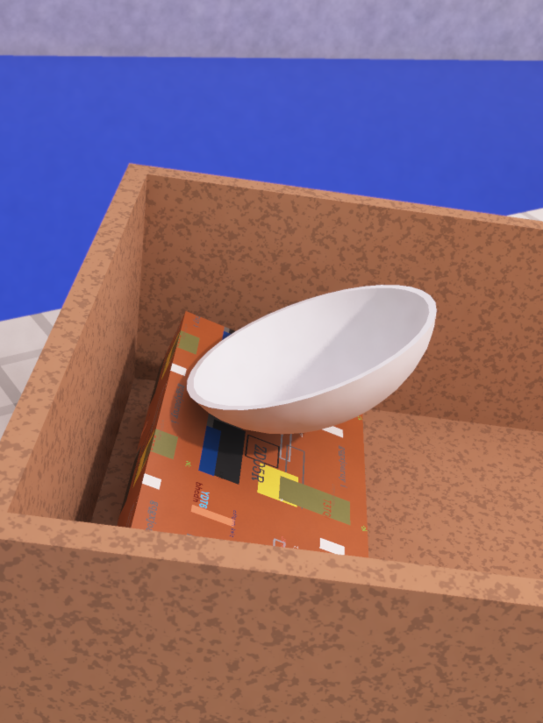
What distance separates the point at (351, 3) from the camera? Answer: Roughly 3.698 m.
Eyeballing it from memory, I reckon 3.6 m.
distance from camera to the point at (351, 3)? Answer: Roughly 3.698 m.
